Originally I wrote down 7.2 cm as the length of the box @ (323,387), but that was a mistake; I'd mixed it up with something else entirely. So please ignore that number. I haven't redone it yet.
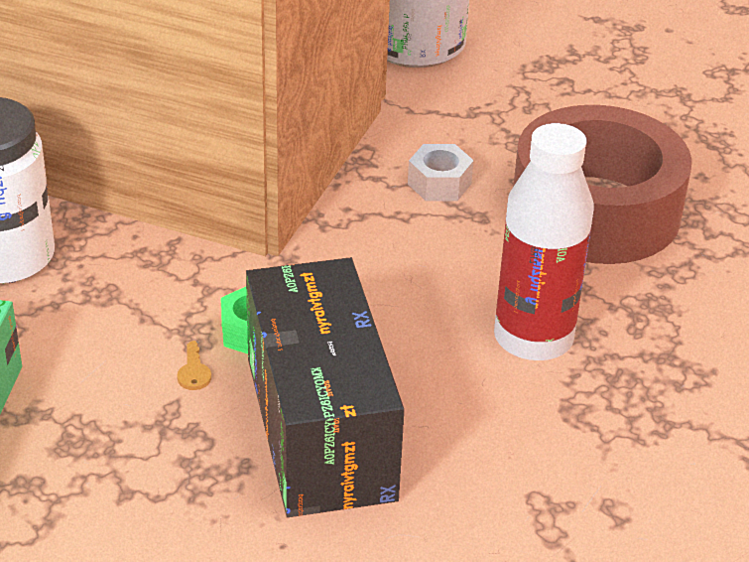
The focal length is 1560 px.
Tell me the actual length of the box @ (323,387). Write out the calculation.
Depth ≈ 87.1 cm
Edges: (296, 264), (356, 507)
Size in pixels = √((356 - 296)² + (507 - 264)²) = 250 px
Physical size = depth × size in pixels / focal length = 87.1 × 250 / 1560 = 14.0 cm
